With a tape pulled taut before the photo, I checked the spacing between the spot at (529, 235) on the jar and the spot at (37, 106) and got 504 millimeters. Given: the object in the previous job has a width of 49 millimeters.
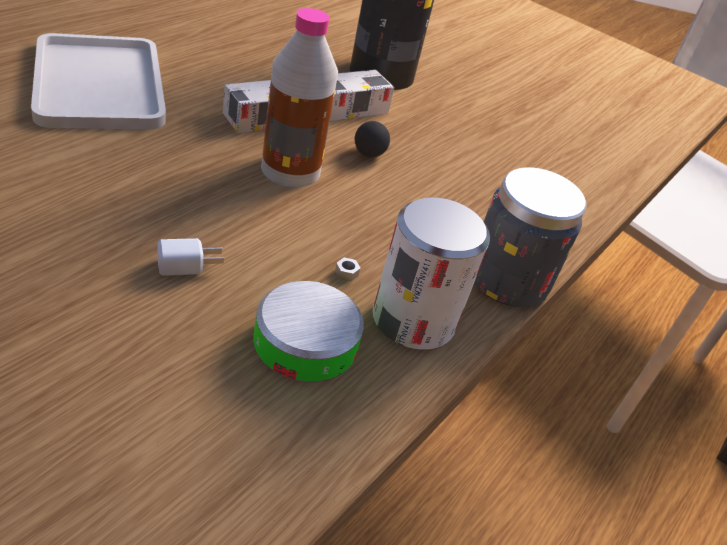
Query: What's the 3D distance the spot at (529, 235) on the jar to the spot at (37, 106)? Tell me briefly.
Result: I get 504 millimeters.
